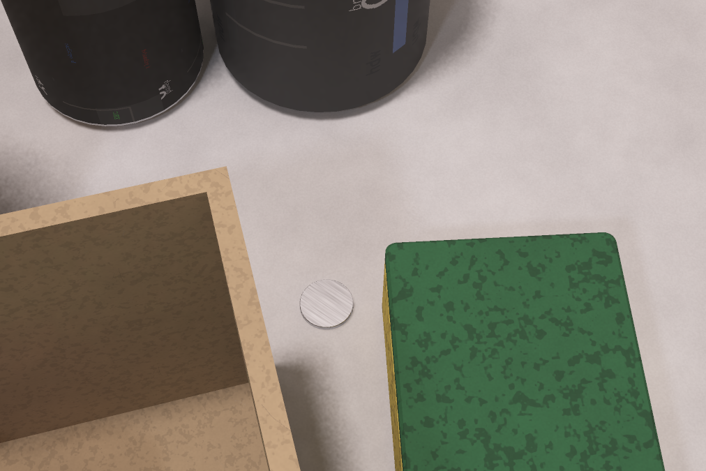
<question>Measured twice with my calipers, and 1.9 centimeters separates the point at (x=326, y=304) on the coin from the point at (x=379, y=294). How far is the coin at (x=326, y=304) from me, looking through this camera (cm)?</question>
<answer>approximately 36.2 centimeters</answer>
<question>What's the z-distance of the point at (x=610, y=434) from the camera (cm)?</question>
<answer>approximately 29.9 centimeters</answer>
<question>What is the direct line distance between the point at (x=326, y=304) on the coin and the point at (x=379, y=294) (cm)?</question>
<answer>1.9 centimeters</answer>
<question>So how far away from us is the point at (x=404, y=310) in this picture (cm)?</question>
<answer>approximately 31.8 centimeters</answer>
